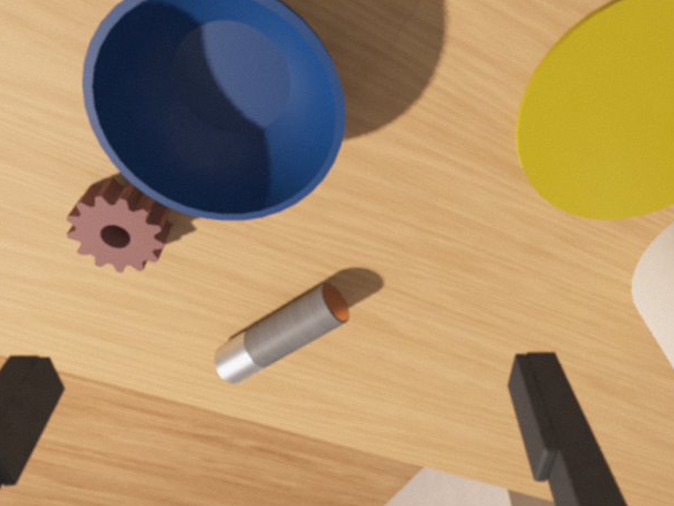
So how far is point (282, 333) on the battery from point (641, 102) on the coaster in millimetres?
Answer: ~179 mm
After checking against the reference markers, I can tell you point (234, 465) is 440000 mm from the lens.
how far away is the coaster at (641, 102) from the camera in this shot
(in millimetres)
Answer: ~204 mm
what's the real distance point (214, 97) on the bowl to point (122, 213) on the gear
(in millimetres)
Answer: ~61 mm
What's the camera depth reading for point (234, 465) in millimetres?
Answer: It looks closer to 1581 mm, so I'd double-check that 440000 mm.
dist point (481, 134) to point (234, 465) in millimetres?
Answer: ~1548 mm
